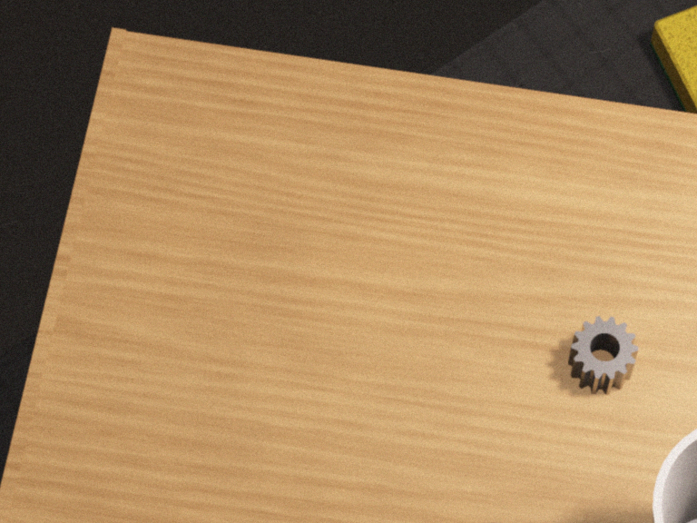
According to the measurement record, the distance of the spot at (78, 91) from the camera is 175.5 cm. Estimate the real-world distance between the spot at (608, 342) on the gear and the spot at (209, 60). 17.4 cm
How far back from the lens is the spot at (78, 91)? 175.5 cm
